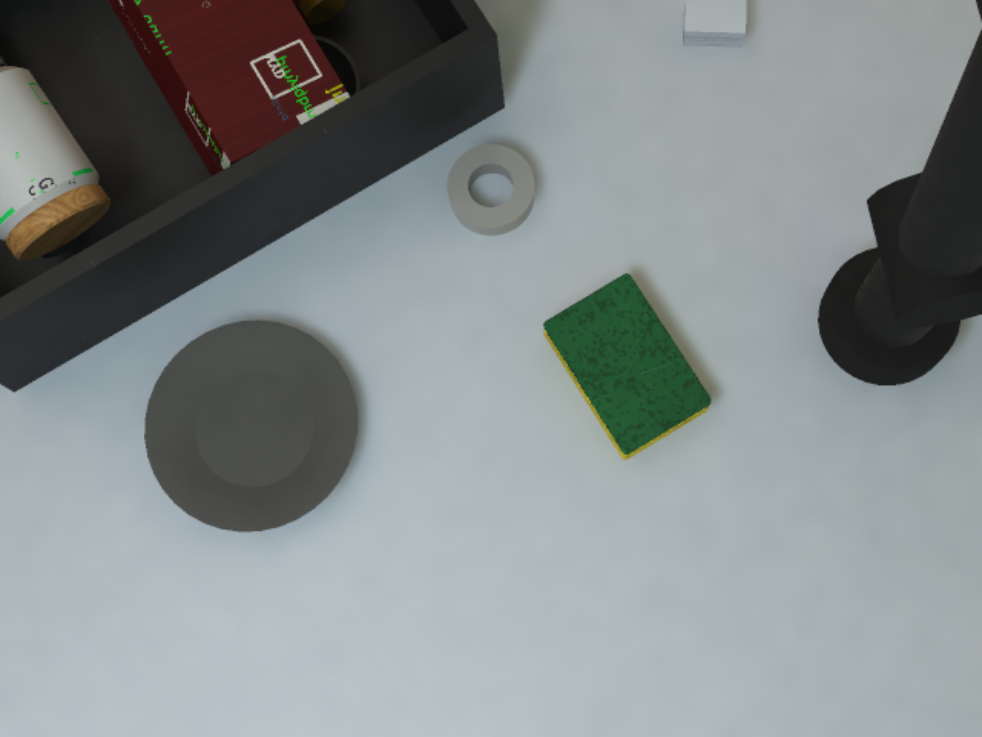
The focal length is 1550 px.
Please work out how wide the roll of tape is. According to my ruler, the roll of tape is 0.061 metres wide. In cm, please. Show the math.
Physical span = 6.1 cm, as given
There's nothing to calculate: the width is 6.1 cm.
